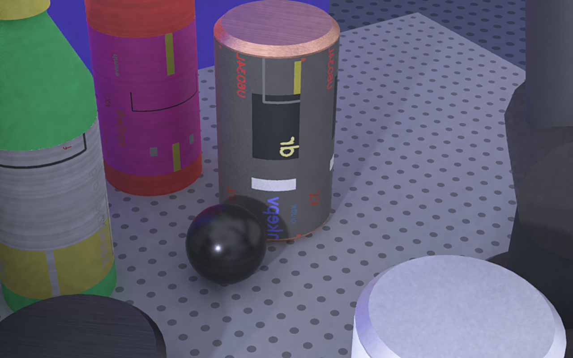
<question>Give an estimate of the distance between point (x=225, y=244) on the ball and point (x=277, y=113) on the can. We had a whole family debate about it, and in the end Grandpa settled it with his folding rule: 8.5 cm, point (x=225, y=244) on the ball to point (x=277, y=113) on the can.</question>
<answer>It comes to 8.5 cm.</answer>
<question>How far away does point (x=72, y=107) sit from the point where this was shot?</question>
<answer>47.1 cm from the camera.</answer>
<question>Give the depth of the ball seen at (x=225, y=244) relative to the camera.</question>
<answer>Depth: 53.5 cm.</answer>
